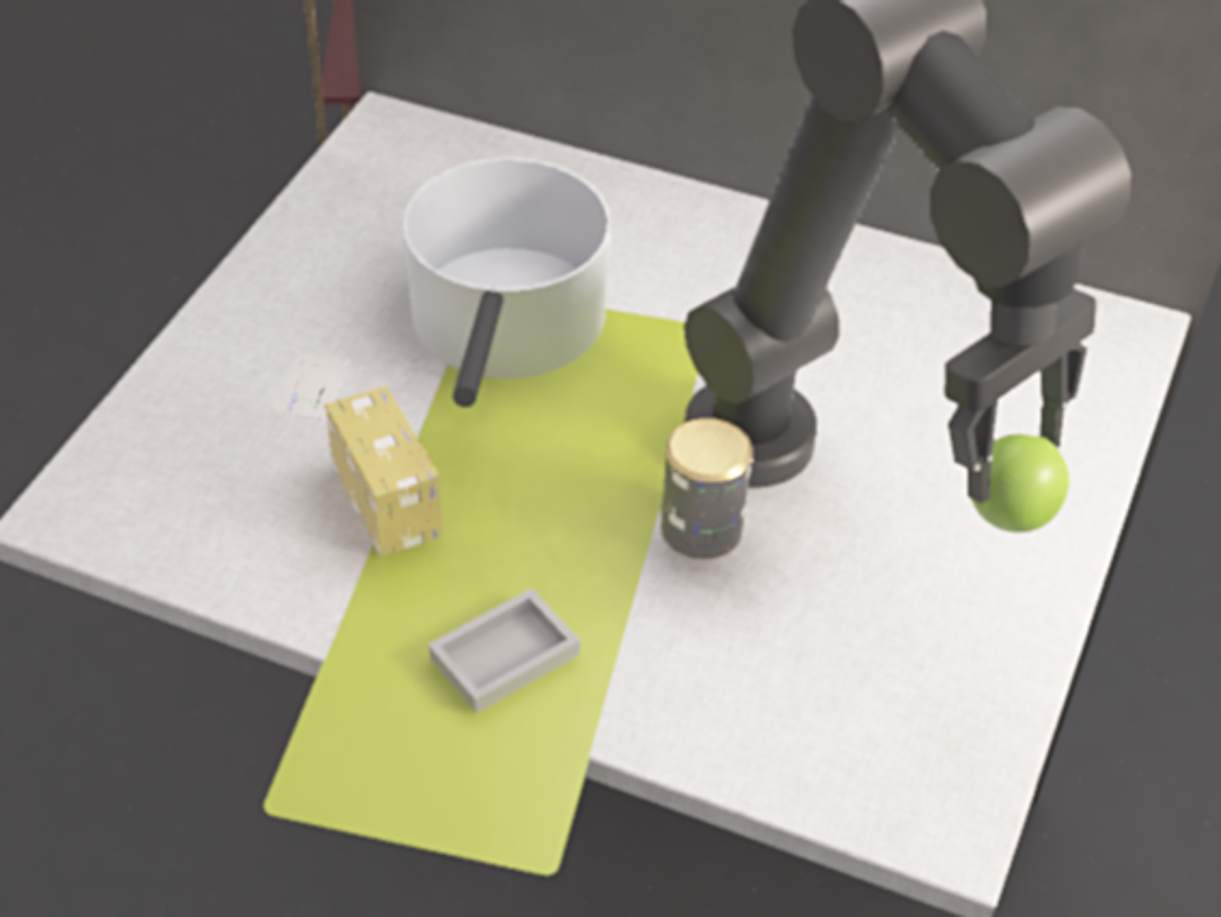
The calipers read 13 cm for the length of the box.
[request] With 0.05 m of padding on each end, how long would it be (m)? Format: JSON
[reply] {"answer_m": 0.23}
